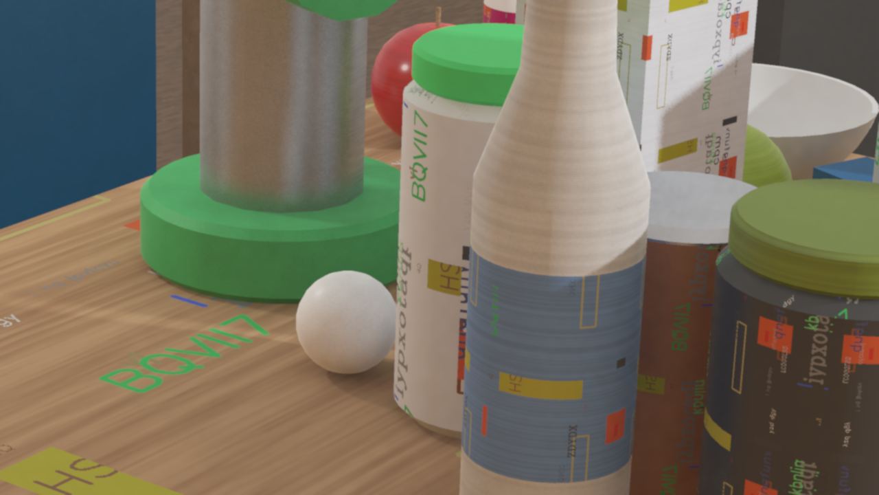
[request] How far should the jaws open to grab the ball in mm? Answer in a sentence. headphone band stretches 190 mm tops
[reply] I'd estimate 41 mm.
